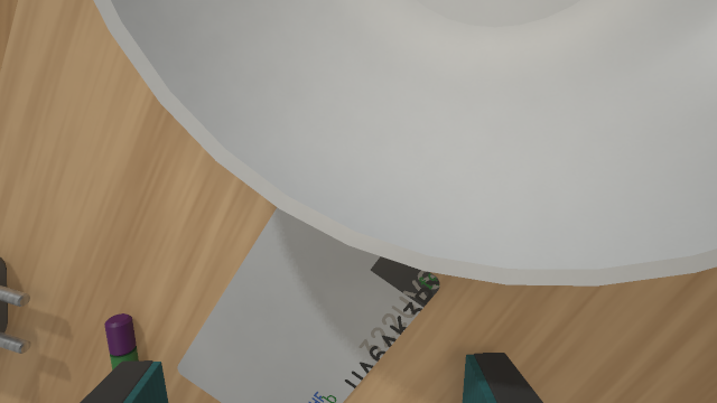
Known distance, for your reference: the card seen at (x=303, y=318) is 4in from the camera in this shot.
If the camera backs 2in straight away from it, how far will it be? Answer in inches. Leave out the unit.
6
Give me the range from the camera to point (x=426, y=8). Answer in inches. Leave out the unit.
3
